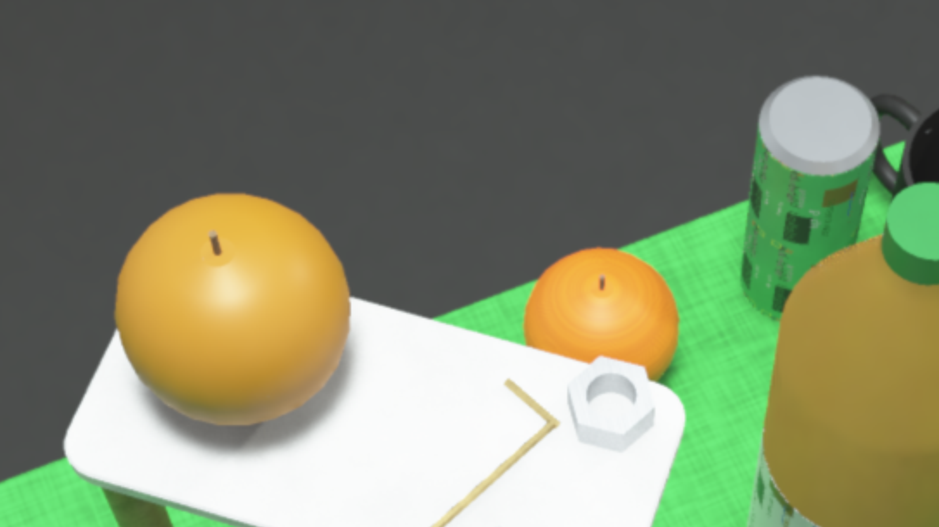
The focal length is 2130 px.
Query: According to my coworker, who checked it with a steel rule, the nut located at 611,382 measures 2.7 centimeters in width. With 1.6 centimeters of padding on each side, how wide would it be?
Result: That would be 5.9 centimeters.
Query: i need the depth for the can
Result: Depth: 93.6 centimeters.
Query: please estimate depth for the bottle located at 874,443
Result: Depth: 75.3 centimeters.
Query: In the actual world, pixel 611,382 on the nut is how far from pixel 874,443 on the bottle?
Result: It comes to 10.8 centimeters.
